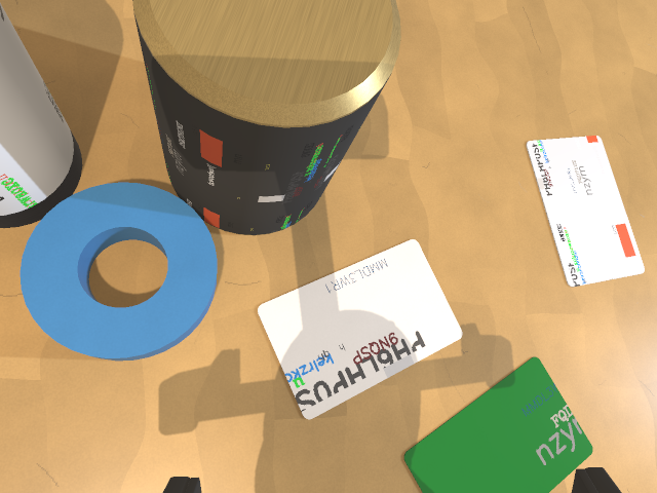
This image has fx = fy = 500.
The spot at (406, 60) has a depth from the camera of 0.276 meters.
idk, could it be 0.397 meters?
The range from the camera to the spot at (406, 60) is 0.276 meters.
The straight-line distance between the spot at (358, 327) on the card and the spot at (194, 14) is 0.147 meters.
